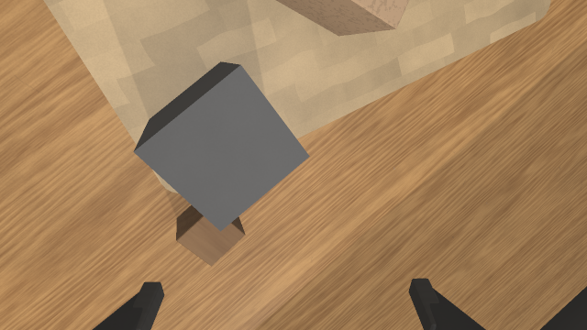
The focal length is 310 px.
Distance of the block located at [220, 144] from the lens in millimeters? 131 millimeters
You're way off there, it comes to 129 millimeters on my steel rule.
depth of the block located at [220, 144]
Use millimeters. 129 millimeters
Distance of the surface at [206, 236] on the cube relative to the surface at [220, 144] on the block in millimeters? 79 millimeters
